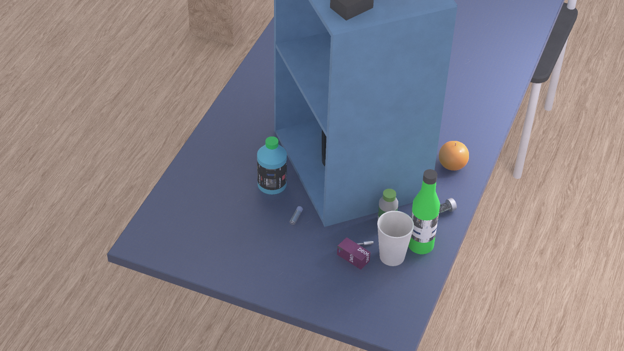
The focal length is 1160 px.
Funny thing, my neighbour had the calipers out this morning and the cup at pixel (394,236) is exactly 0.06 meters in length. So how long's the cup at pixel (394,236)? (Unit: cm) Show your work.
Physical size: about 6.0 cm (given)
There's nothing to calculate: the length is 6.0 cm.
